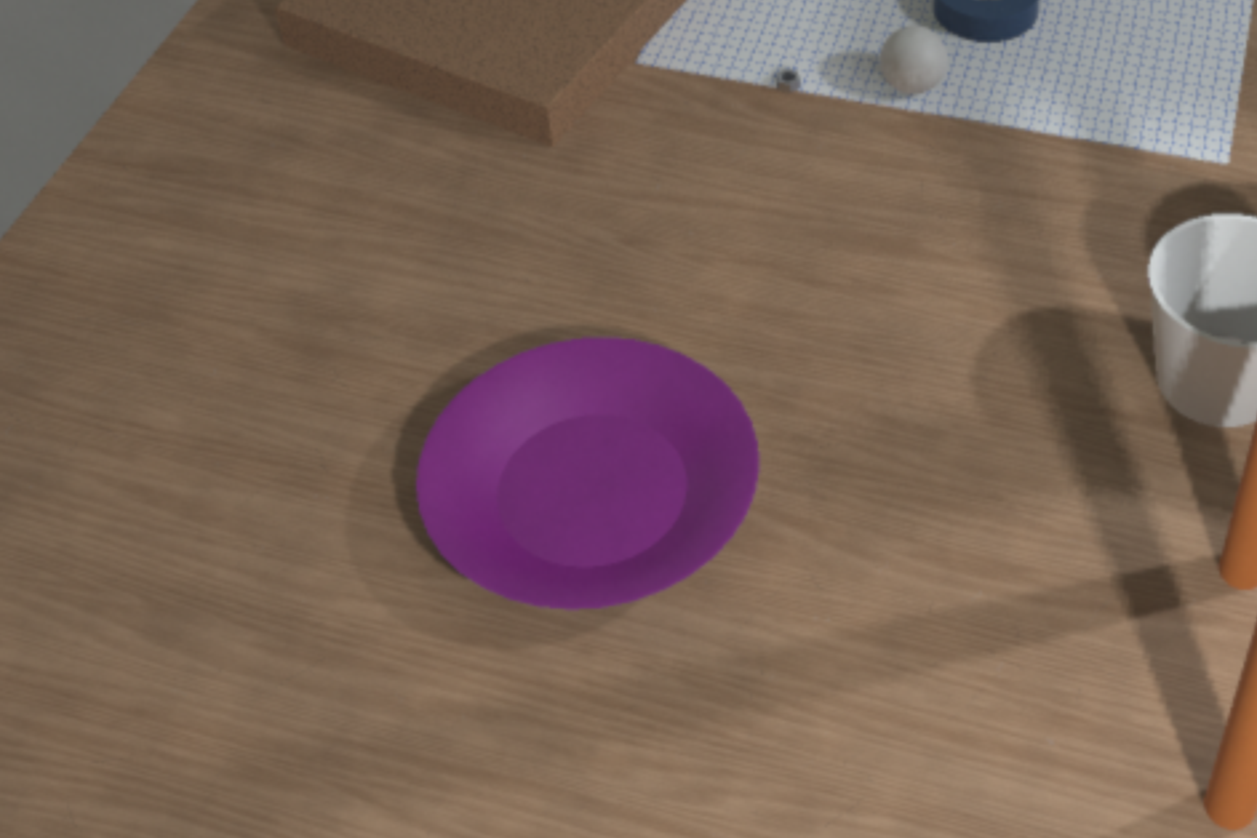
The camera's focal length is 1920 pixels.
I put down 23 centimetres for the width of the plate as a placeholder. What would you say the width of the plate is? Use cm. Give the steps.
Distance from the camera ≈ 91.0 cm
Opposite edges: (420, 472), (756, 472)
Span in the image = 756 − 420 = 336 px
True span = distance from the camera × span in the image / focal length = 91.0 × 336 / 1920 = 15.9 cm
